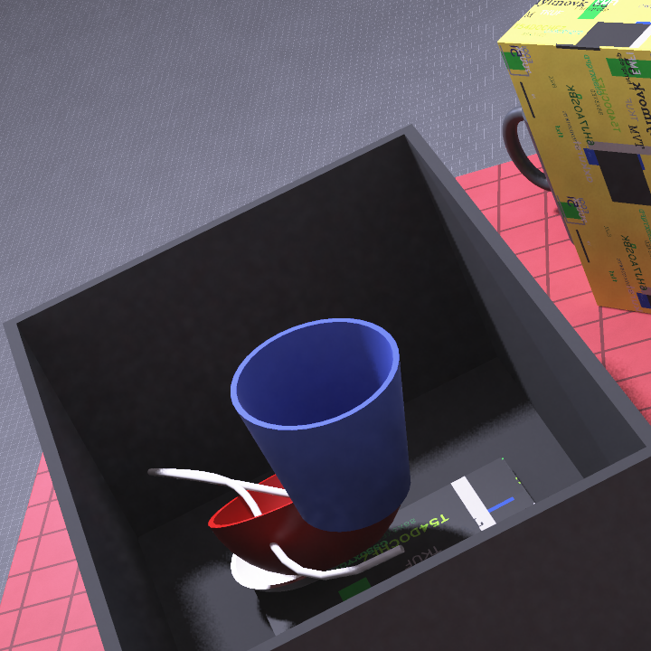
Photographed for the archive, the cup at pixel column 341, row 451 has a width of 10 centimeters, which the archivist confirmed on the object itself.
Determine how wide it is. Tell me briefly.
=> 10 centimeters wide.
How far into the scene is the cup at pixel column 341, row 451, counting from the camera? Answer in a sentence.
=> It's 140 centimeters away.
